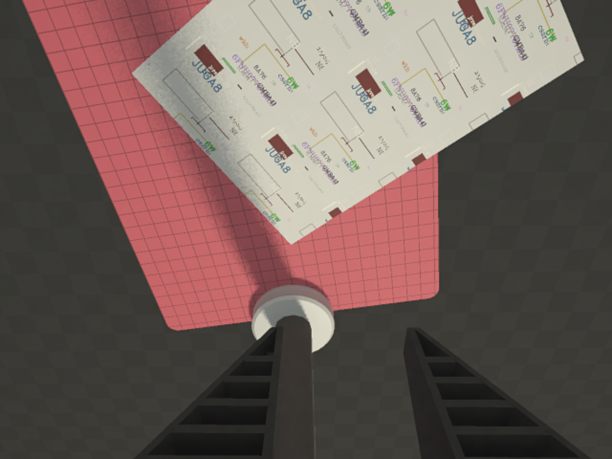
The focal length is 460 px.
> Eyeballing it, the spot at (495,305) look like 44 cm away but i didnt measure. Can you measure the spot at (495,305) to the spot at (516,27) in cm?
About 29 cm.
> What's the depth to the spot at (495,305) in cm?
About 51 cm.
